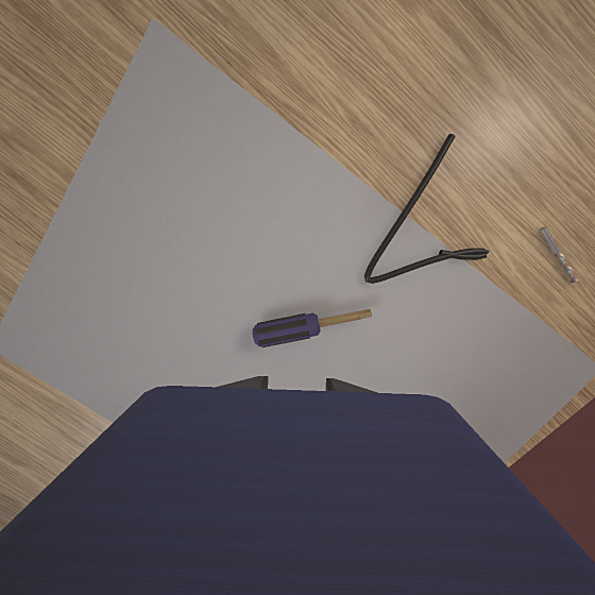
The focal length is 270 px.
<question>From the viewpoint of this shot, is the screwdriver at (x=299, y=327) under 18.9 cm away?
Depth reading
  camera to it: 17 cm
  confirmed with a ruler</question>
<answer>Yes.</answer>
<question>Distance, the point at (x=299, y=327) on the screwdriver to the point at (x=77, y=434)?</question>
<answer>It comes to 19.6 cm.</answer>
